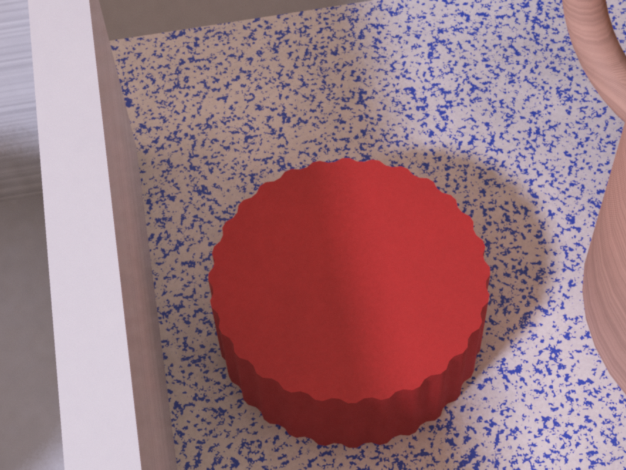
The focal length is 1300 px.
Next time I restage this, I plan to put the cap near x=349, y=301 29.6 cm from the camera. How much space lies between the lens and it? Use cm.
Close to 27.4 cm.

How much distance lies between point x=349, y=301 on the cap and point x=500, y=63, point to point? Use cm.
My estimate is 9.4 cm.

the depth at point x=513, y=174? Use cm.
Estimated at 31.8 cm.

